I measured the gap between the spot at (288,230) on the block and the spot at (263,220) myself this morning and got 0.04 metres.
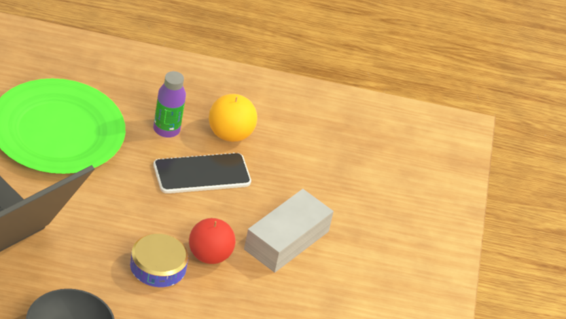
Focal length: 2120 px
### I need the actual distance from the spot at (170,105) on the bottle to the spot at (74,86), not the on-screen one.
Straight line: 0.17 metres.

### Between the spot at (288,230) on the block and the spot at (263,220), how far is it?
0.04 metres

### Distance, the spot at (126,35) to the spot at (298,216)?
It comes to 1.31 metres.

